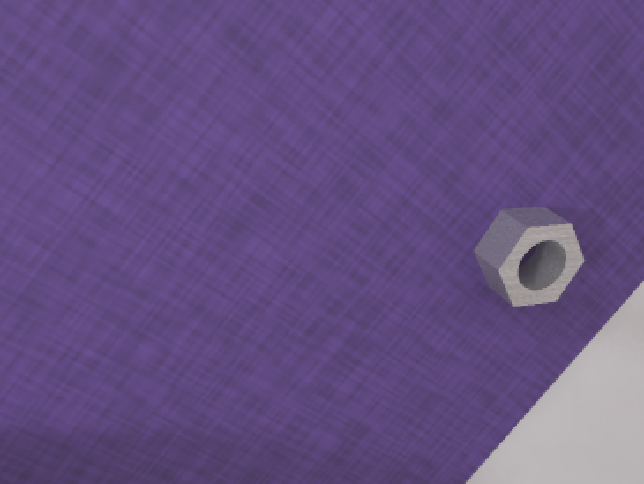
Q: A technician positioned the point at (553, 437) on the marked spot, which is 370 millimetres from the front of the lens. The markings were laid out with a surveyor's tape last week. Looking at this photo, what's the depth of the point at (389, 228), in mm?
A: 284
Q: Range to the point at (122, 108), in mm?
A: 229
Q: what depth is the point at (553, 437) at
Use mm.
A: 370
